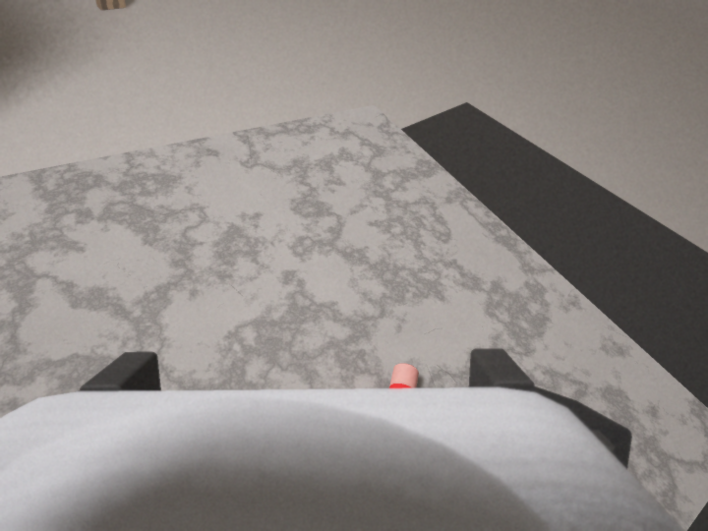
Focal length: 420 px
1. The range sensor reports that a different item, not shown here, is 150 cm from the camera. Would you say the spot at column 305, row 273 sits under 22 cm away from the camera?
nope
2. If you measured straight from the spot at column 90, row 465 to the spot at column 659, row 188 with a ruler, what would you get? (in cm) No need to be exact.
215 cm
